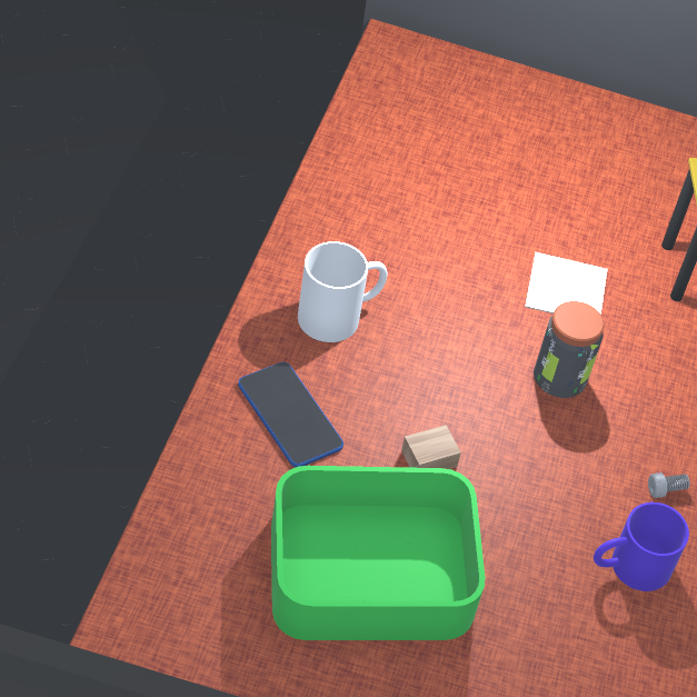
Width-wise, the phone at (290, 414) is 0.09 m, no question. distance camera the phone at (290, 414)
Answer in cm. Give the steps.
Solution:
Actual span = 9.0 cm (your figure)
Edges: (267, 430), (313, 398)
Span in pixels = sqrt((313 - 267)^2 + (430 - 398)^2) = 56 px
Focal length ≈ 1680 px
Depth = focal length * actual span / span in pixels = 1680 * 9.0 / 56 = 270.0 cm
